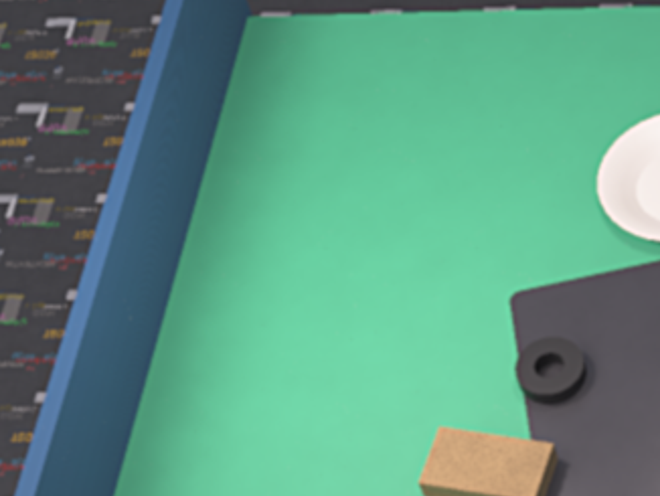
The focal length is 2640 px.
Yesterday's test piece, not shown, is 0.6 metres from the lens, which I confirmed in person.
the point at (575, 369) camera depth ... 2.7 metres
